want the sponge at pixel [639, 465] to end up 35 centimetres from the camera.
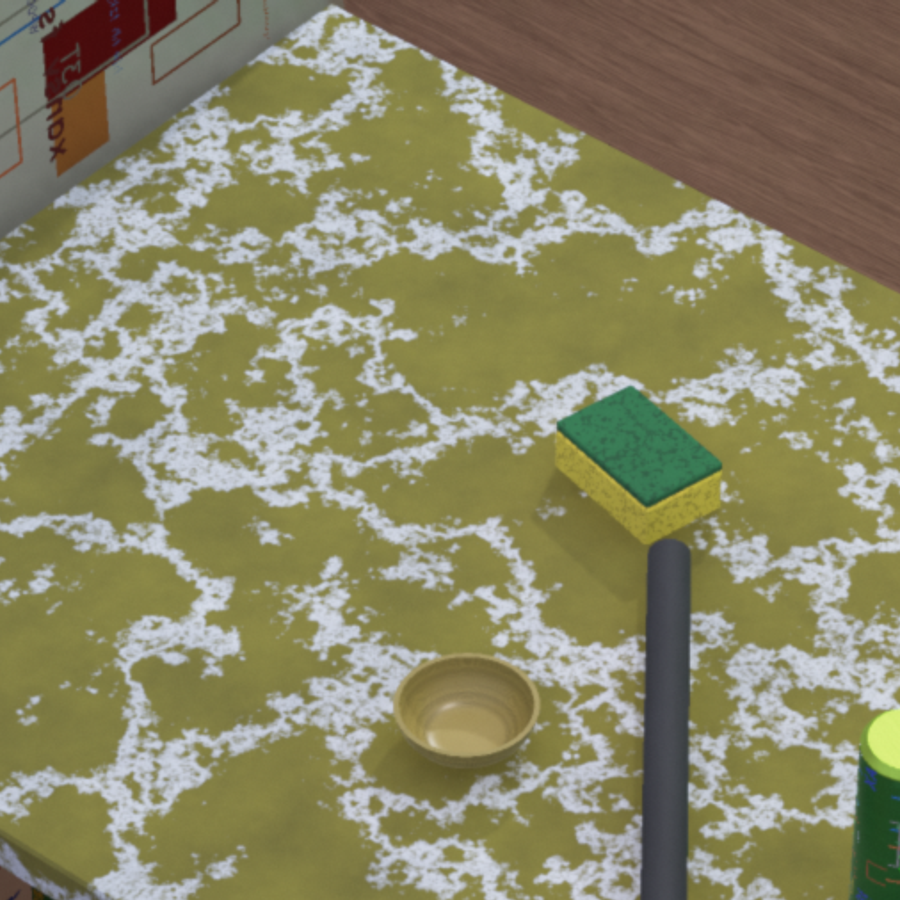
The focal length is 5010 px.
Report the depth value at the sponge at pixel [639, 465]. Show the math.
Real span ~ 9.5 cm
Edge pixels: (579, 411), (698, 517)
Apparent span = sqrt((698 - 579)**2 + (517 - 411)**2) = 159 px
Distance = focal length * real span / apparent span = 5010 * 9.5 / 159 = 299.3 cm
